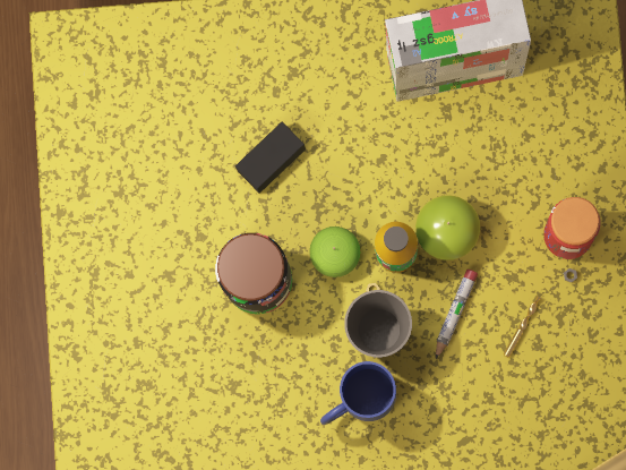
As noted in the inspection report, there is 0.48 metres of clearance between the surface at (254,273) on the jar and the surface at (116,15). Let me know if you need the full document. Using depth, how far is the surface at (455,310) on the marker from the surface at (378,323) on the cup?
0.11 metres
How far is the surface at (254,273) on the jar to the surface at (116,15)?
0.48 metres
